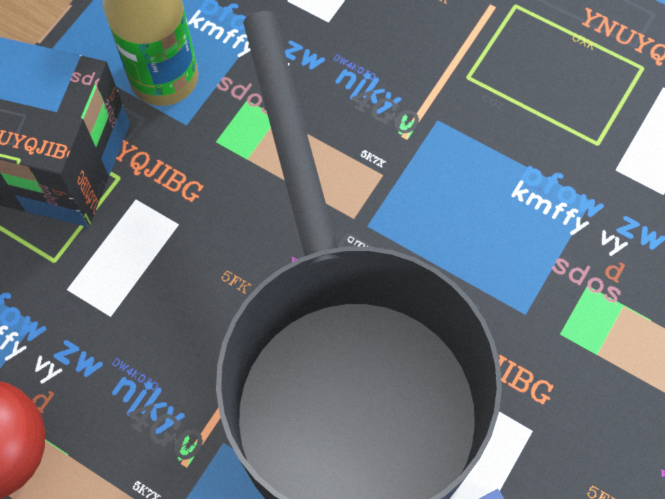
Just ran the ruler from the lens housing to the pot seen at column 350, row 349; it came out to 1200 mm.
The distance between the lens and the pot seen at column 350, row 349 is 1200 mm.
